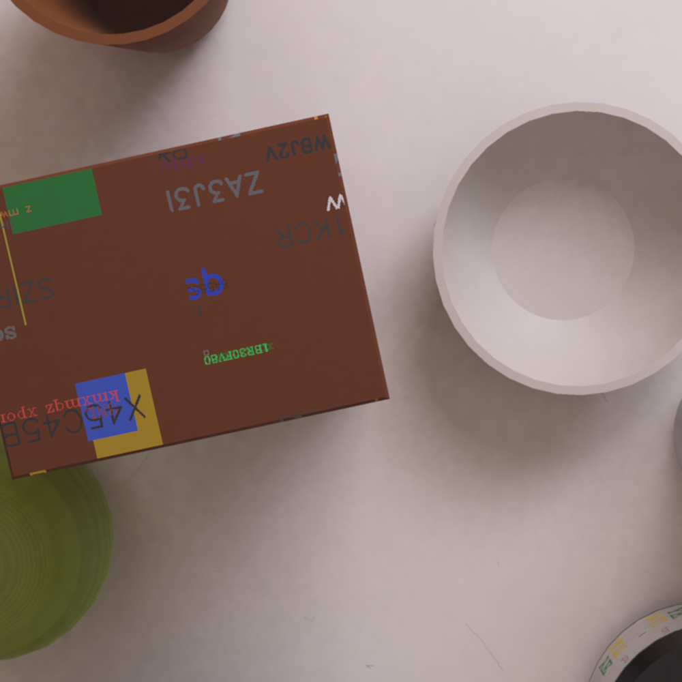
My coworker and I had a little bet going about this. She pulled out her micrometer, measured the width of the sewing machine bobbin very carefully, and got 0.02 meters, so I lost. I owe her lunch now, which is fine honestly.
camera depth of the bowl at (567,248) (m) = 0.47
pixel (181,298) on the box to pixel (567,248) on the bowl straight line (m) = 0.207
